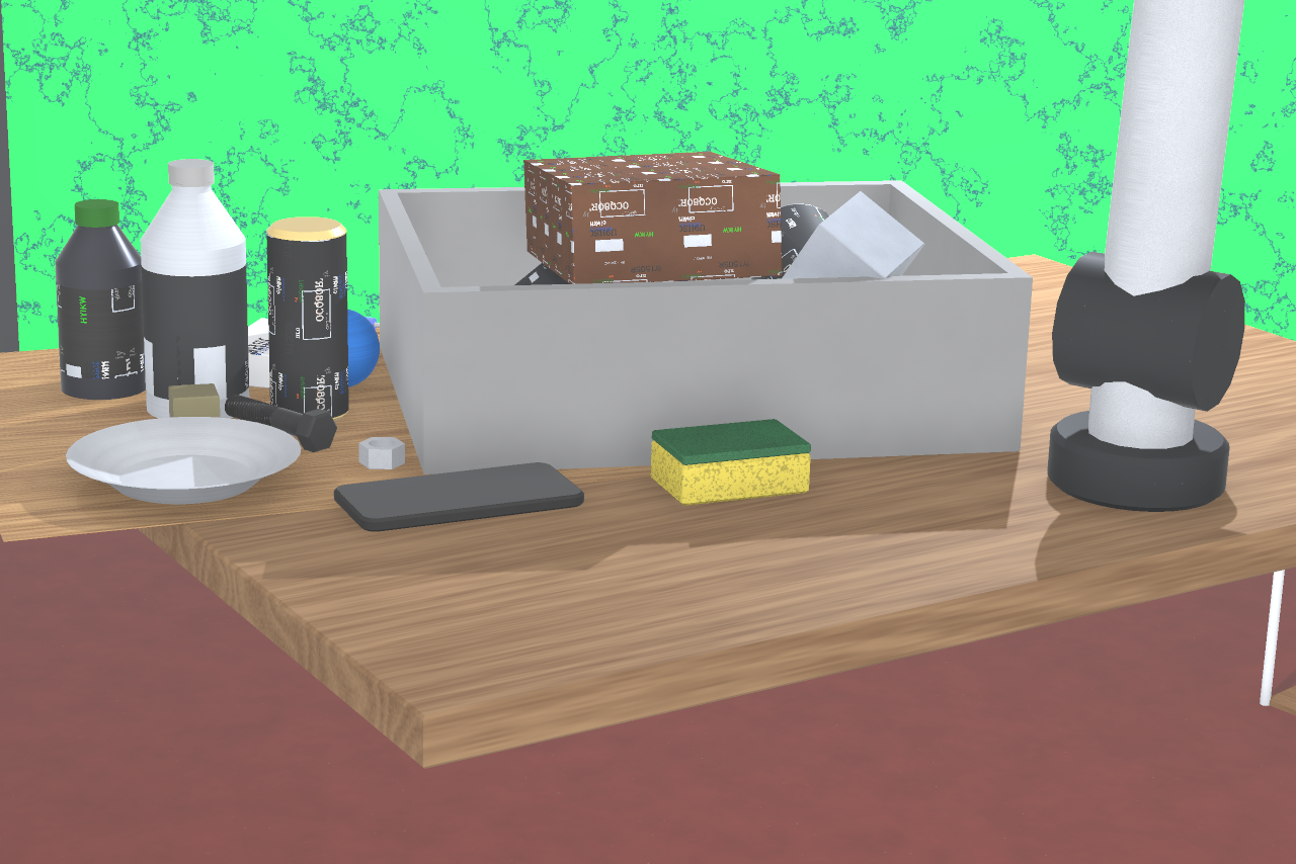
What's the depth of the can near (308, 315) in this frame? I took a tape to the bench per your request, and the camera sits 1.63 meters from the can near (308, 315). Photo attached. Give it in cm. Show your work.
Depth = 163.0 cm (from the question)
No estimate is needed, so the answer is 163.0 cm.
